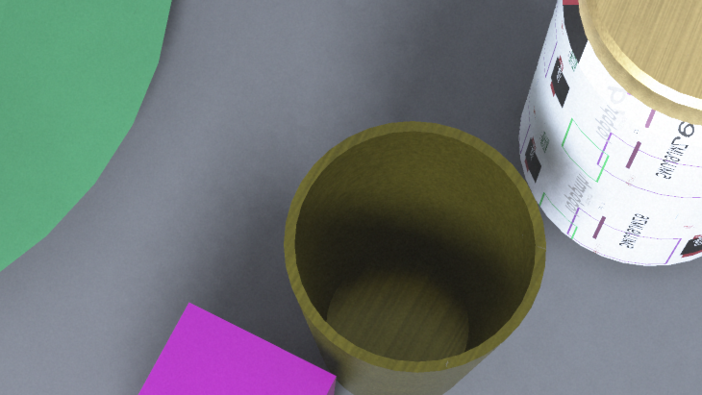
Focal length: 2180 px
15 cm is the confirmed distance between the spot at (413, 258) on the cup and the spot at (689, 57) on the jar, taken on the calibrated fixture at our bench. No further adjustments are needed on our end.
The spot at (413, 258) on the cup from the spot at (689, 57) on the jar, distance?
15 cm
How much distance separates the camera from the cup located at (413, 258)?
Approximately 70 cm
